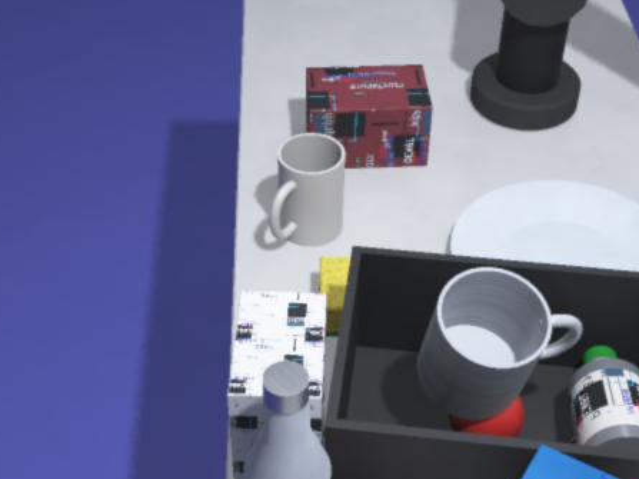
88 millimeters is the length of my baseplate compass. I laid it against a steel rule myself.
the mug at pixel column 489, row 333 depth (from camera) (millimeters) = 937
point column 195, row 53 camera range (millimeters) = 2719
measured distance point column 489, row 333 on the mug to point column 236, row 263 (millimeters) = 295
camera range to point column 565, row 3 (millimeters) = 1188
